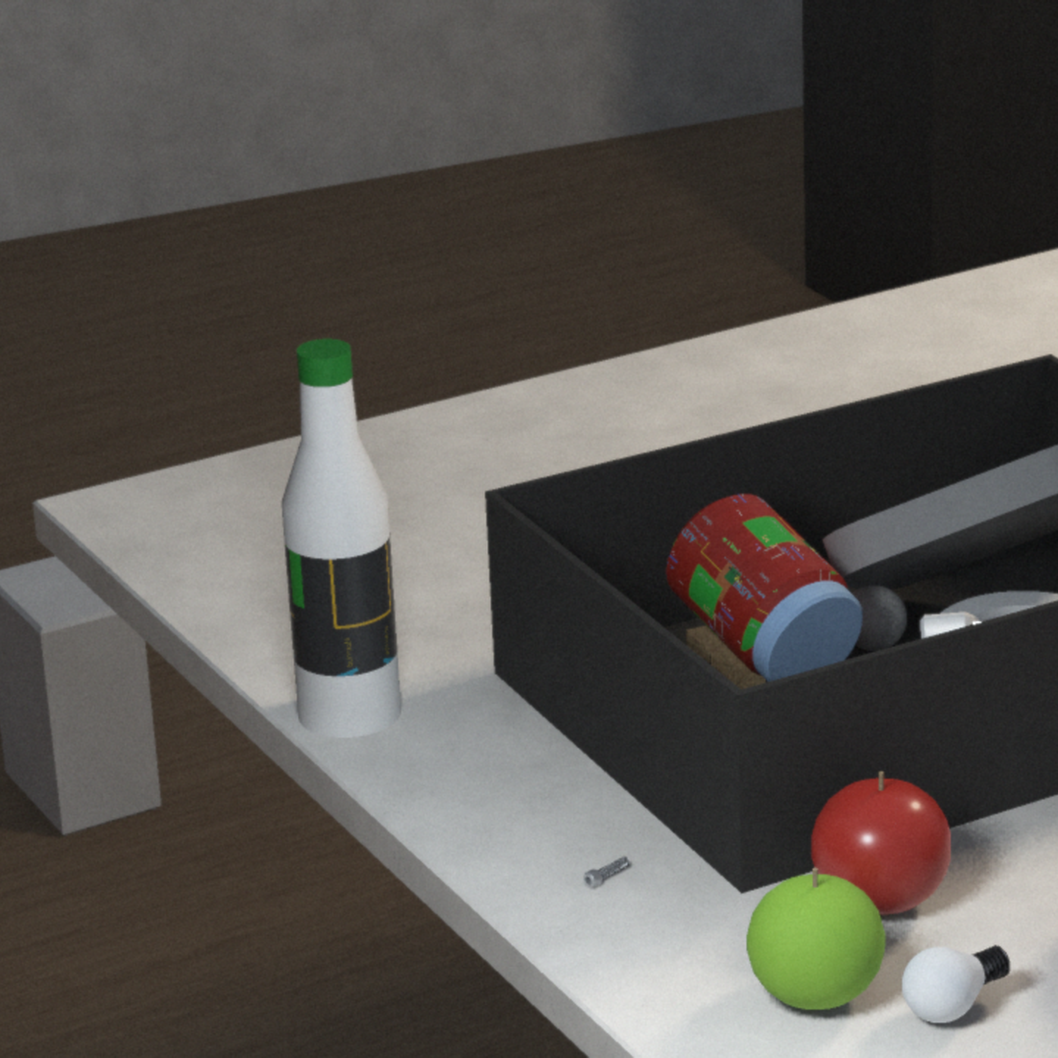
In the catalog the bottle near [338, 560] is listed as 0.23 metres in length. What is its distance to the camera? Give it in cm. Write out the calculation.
Physical size = 23.0 cm (your figure)
Edge pixels: (323, 339), (350, 736)
Size in the image = √((350 − 323)² + (736 − 339)²) = 398 px
Focal length ≈ 3590 px
Distance = focal length × physical size ÷ size in the image = 3590 × 23.0 ÷ 398 = 207.5 cm
